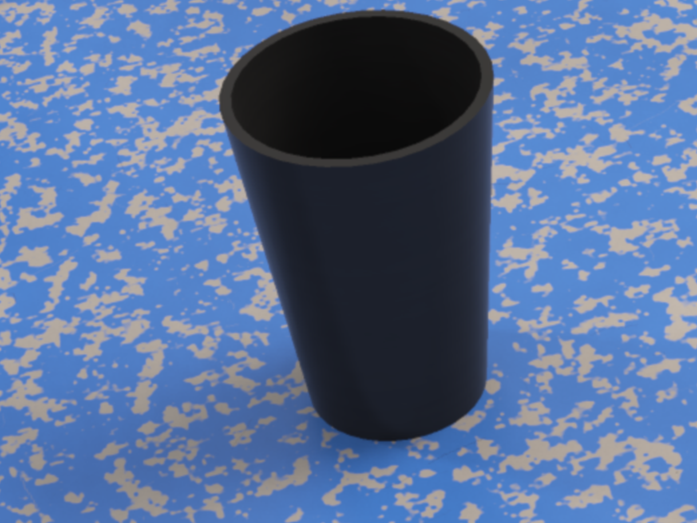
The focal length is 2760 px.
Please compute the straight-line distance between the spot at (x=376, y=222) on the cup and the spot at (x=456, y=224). around 0.023 meters
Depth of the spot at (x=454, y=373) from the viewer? around 0.705 meters
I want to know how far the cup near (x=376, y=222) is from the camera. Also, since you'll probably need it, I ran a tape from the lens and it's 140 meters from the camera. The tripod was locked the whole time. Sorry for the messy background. That 140 meters doesn't fit this picture. I'd estimate 0.661 meters.
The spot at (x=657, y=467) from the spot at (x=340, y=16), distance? around 0.14 meters
